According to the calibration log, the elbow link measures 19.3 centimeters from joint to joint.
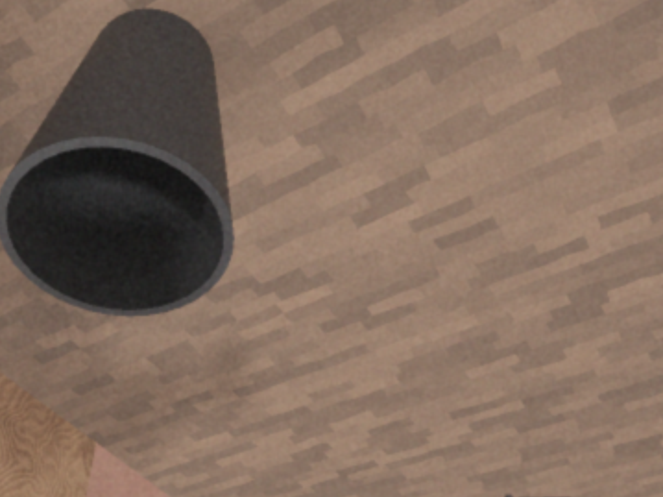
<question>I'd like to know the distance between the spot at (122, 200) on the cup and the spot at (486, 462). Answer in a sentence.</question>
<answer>I'd say 33.4 centimeters.</answer>
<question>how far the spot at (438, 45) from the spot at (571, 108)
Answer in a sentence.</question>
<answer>It comes to 6.4 centimeters.</answer>
